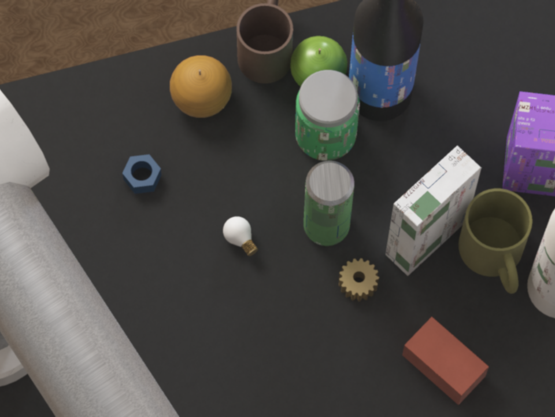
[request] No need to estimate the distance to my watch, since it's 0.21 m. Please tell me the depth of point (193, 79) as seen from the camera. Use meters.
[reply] 2.31 m.
